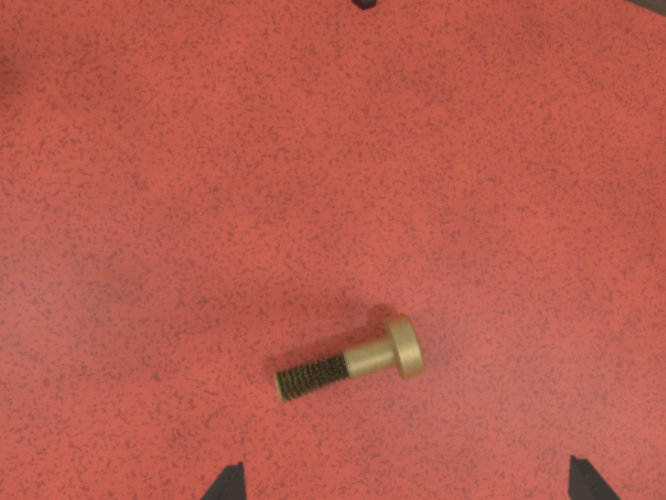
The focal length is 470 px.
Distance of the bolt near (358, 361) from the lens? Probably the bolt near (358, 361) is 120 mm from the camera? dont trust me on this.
265 mm
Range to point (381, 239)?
298 mm
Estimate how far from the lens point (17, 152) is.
294 mm
